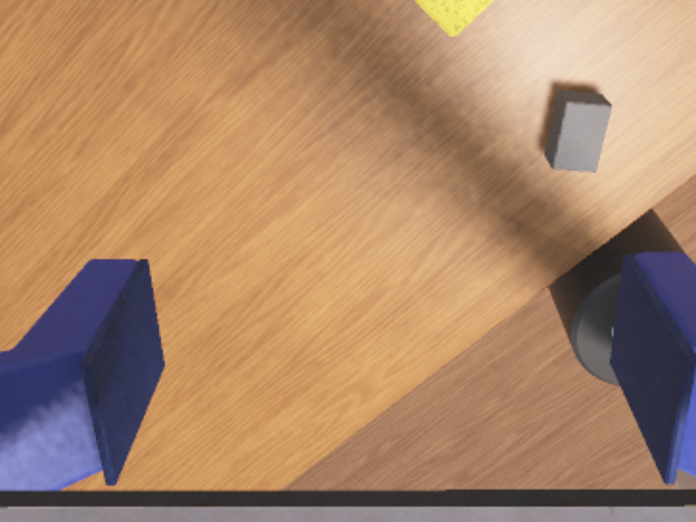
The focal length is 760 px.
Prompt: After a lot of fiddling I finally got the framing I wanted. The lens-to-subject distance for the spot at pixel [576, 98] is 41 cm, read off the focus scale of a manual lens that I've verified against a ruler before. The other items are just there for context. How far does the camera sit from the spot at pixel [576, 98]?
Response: 41 cm

